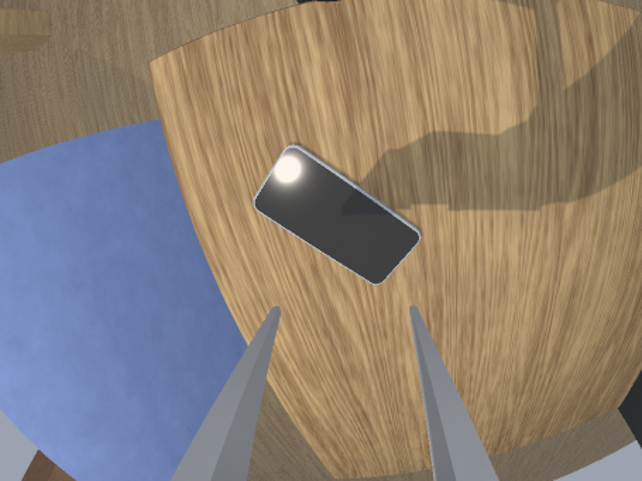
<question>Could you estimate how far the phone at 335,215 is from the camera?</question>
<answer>about 278 millimeters</answer>
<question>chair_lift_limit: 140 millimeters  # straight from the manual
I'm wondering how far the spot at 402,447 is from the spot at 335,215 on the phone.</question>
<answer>about 461 millimeters</answer>
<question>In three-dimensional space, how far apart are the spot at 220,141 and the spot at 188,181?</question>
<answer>about 54 millimeters</answer>
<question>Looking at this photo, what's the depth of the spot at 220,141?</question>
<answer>about 268 millimeters</answer>
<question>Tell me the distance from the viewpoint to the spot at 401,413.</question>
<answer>about 414 millimeters</answer>
